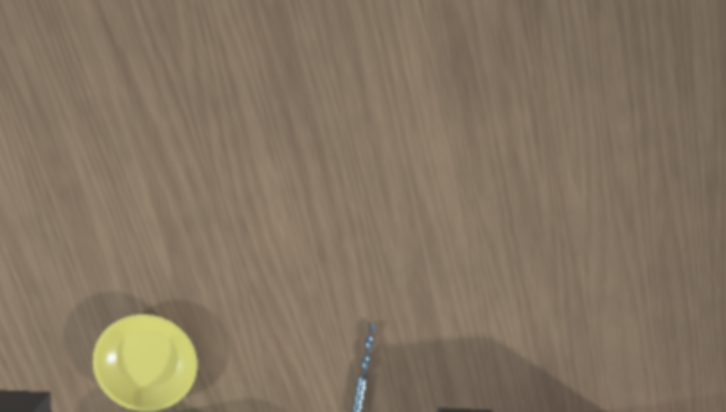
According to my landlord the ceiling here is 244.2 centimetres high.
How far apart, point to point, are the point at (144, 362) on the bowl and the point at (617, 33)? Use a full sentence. The straight-line distance between the point at (144, 362) on the bowl and the point at (617, 33) is 43.2 centimetres.
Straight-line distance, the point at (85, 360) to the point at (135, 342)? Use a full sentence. Measured point to point, the point at (85, 360) and the point at (135, 342) are 4.6 centimetres apart.
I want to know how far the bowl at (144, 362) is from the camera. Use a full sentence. The distance from the camera to the bowl at (144, 362) is 41.6 centimetres.
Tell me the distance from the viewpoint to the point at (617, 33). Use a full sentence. The camera sees the point at (617, 33) at a depth of 47.6 centimetres.
